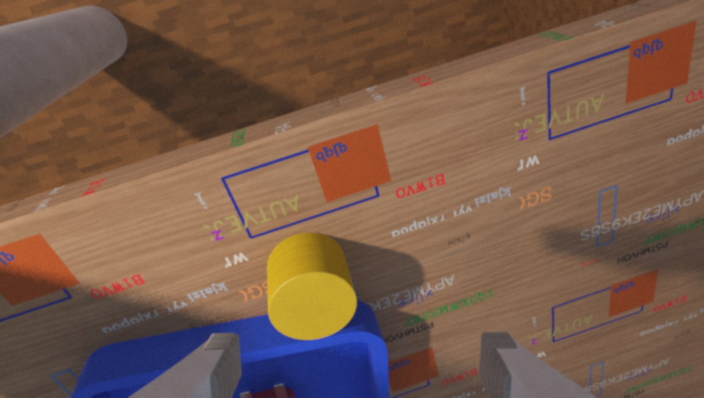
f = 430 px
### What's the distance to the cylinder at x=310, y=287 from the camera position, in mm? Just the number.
217

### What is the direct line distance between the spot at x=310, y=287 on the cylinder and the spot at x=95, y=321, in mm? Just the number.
134

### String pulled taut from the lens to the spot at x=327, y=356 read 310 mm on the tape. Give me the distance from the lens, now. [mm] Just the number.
310

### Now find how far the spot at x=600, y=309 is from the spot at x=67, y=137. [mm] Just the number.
911

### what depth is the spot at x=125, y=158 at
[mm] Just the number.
860

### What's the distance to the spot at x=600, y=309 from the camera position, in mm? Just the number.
349

